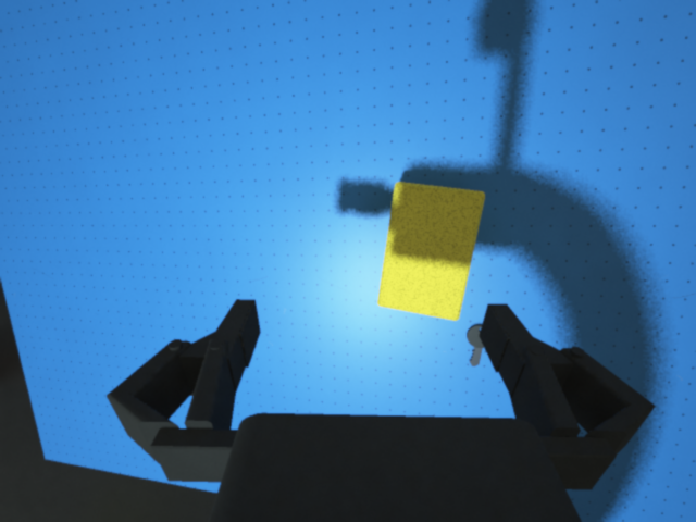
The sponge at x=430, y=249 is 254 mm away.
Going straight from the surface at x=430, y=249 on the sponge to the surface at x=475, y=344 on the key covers 103 mm.
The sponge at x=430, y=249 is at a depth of 254 mm.
